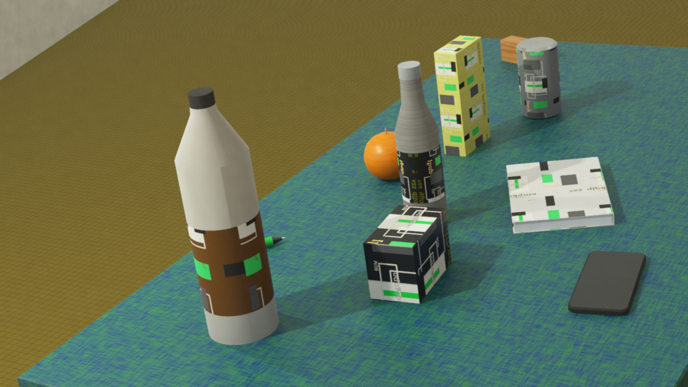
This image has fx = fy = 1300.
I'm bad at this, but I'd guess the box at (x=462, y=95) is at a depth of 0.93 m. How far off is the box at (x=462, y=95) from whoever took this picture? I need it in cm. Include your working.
True size ≈ 18.1 cm
Opposite edges: (456, 38), (467, 155)
Size in pixels = √((467 − 456)² + (155 − 38)²) = 118 px
Depth = focal length × true size / size in pixels = 1300 × 18.1 / 118 = 199.4 cm
